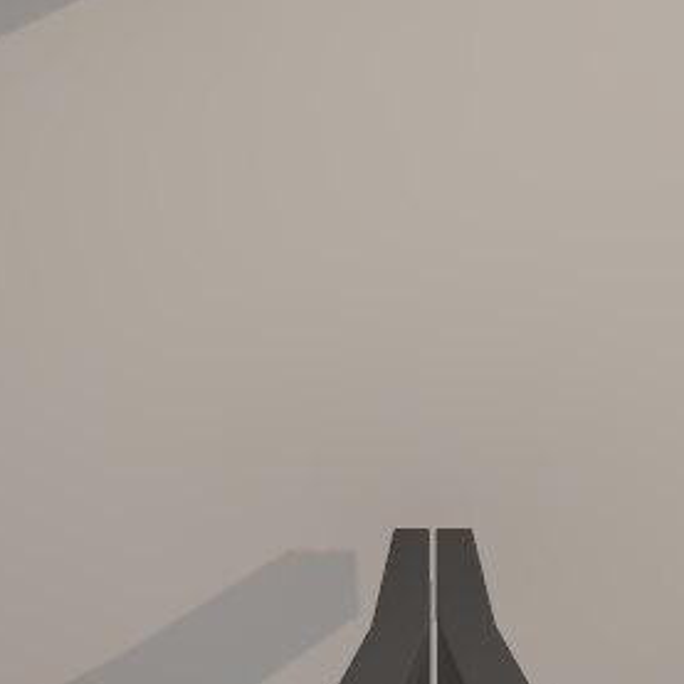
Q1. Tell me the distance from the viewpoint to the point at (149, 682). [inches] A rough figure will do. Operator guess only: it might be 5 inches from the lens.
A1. 6 inches

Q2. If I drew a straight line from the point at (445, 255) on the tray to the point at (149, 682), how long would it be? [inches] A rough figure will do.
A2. 3 inches

